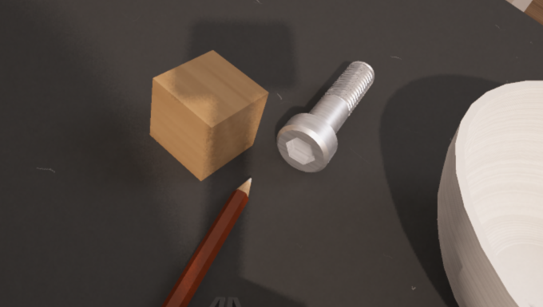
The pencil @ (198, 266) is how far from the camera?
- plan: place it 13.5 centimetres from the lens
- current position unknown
~15.5 centimetres
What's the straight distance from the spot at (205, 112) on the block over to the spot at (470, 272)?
~10.1 centimetres
